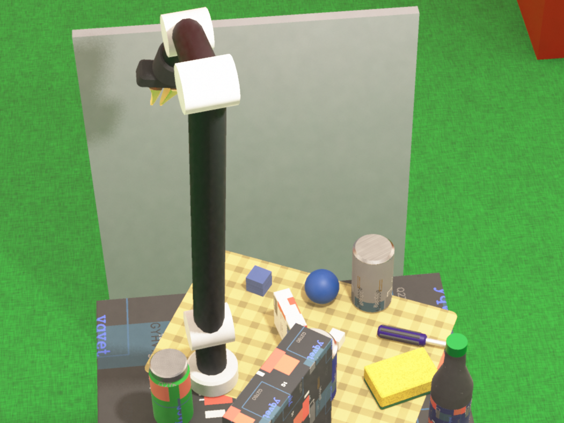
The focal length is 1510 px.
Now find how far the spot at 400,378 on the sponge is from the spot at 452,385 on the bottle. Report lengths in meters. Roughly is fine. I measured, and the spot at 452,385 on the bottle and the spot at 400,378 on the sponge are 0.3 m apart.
0.3 m.
